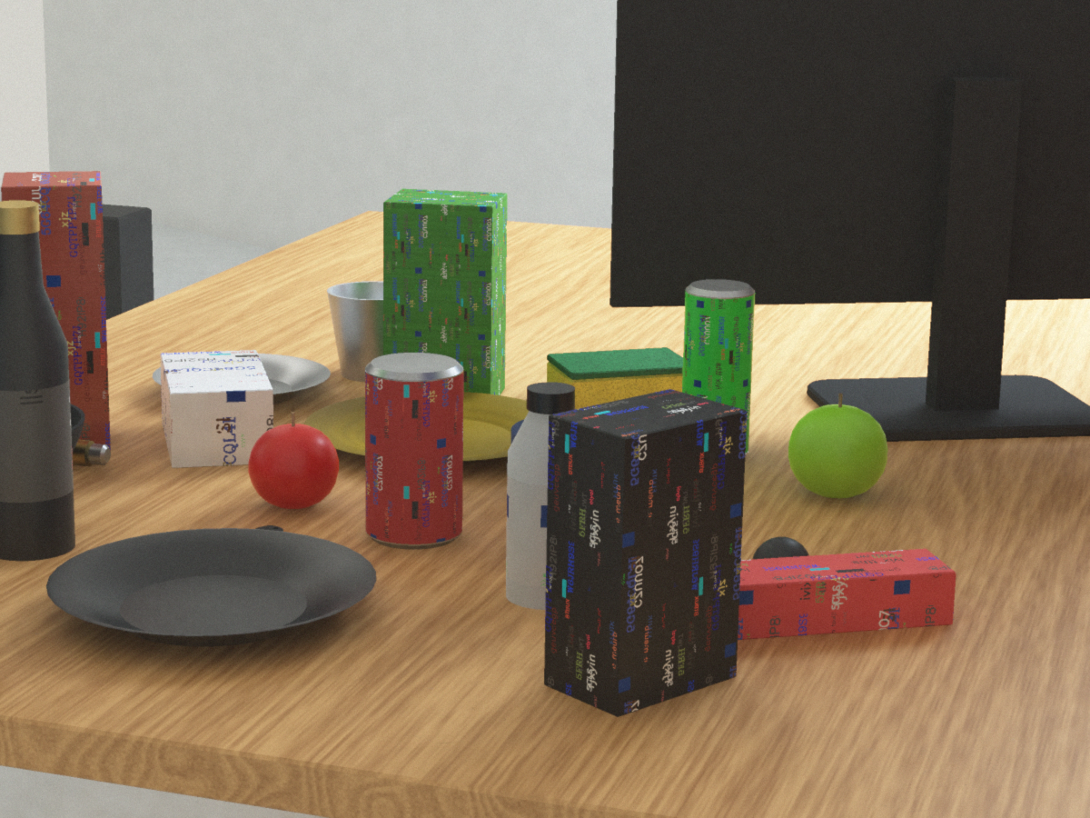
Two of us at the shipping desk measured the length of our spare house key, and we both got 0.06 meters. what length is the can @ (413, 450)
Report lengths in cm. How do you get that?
Distance from the camera ≈ 150.9 cm
Endpoints: (414, 353), (414, 549)
Span in the image = 549 - 353 = 196 px
Focal length ≈ 2250 px
Physical span = distance from the camera × span in the image / focal length = 150.9 × 196 / 2250 = 13.1 cm
